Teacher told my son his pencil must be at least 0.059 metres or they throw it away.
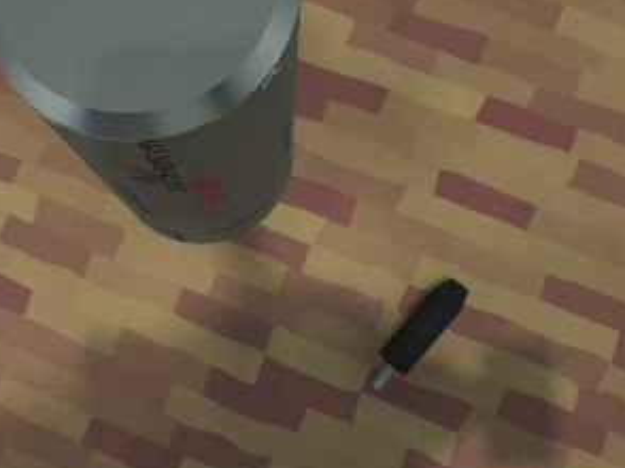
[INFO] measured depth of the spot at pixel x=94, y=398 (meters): 0.233
